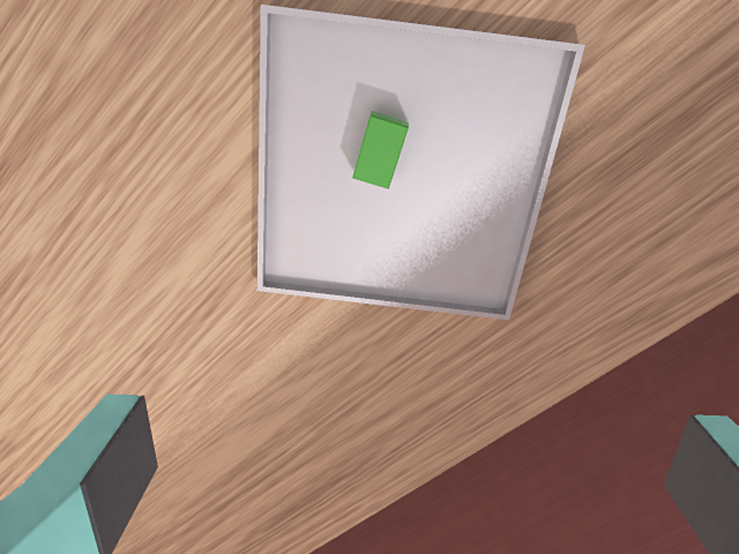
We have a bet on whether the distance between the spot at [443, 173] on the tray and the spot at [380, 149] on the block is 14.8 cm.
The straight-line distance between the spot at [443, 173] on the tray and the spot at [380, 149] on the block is 5.8 cm.
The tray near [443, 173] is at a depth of 38.3 cm.
